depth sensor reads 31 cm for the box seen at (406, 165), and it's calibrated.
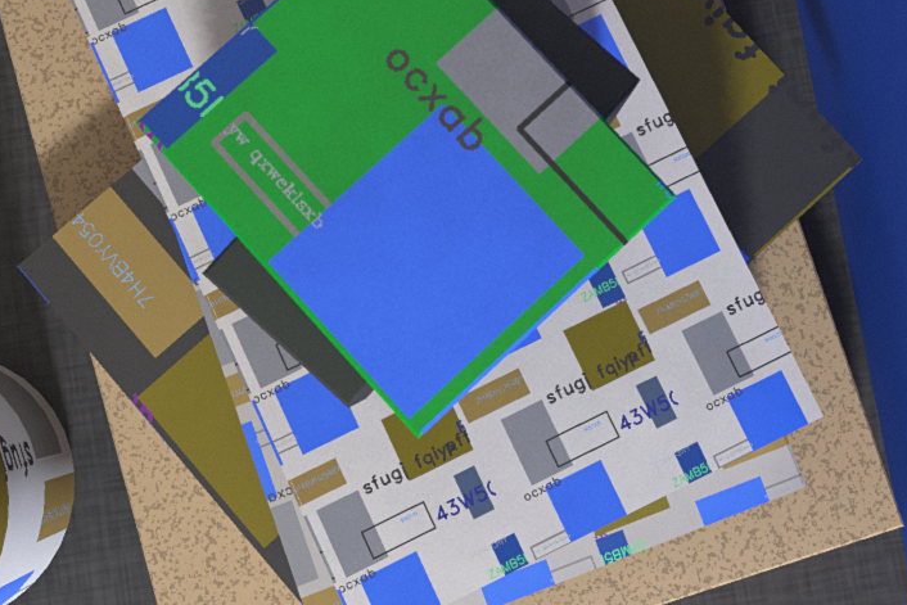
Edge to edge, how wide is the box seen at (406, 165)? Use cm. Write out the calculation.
Depth ≈ 31.0 cm, as given
Endpoints: (267, 6), (547, 317)
Size in pixels = sqrt((547 - 267)^2 + (317 - 6)^2) = 418 px
Focal length ≈ 1500 px
True size = depth * size in pixels / focal length = 31.0 * 418 / 1500 = 8.6 cm
